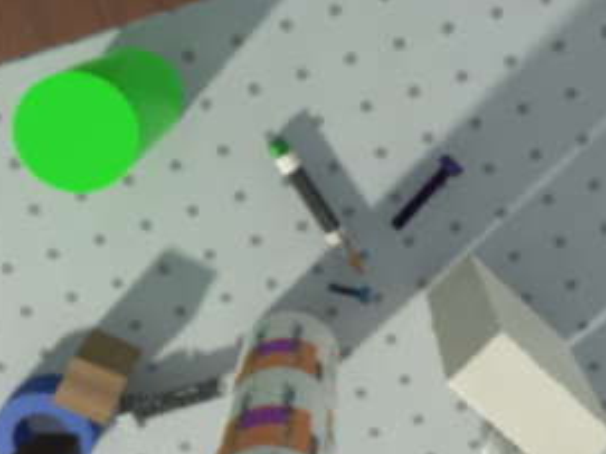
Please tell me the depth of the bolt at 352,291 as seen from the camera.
422 mm

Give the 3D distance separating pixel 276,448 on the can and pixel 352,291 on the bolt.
122 mm

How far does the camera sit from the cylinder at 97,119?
315 mm

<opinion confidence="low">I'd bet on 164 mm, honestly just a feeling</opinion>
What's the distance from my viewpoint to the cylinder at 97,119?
315 mm

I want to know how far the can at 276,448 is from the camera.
318 mm

